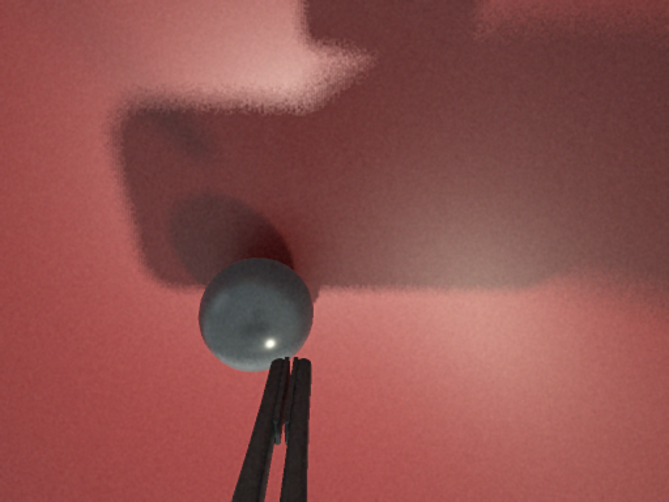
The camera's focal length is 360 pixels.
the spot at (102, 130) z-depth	12 cm
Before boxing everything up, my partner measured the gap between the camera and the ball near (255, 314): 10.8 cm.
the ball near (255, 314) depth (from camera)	10.8 cm
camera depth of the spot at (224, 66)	11.2 cm
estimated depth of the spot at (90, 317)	15.2 cm
